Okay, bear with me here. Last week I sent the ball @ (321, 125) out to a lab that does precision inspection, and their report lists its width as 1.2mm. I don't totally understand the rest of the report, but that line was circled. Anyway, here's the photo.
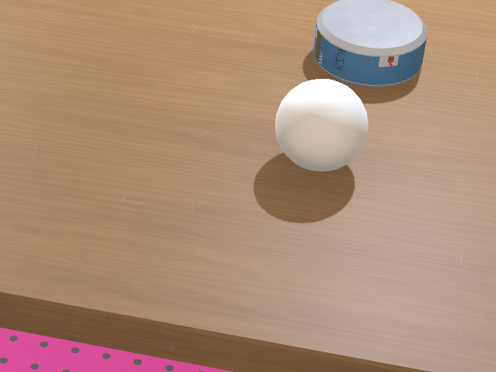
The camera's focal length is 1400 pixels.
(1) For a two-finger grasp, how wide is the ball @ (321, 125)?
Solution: I think there's been a mix-up: it looks like 62mm, not 1.2mm.
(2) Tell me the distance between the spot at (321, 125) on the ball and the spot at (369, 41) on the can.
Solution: 143mm
